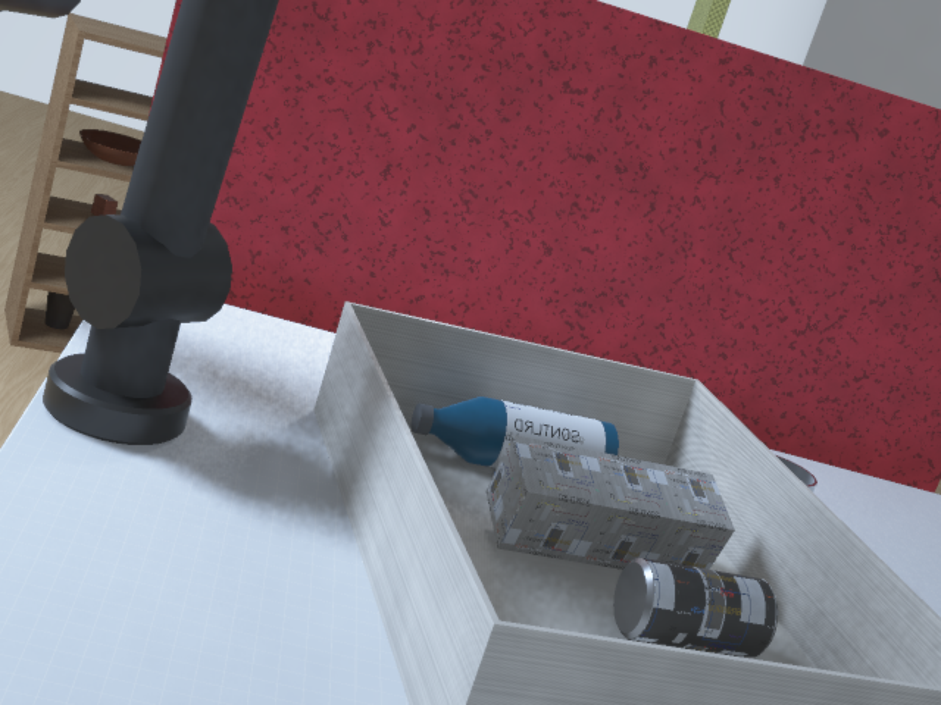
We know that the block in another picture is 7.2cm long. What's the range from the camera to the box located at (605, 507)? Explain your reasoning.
True size ≈ 22.3 cm
Edge pixels: (488, 488), (730, 536)
Size in the image = √((730 − 488)² + (536 − 488)²) = 247 px
Focal length ≈ 1380 px
Distance from the camera = focal length × true size ÷ size in the image = 1380 × 22.3 ÷ 247 = 124.6 cm
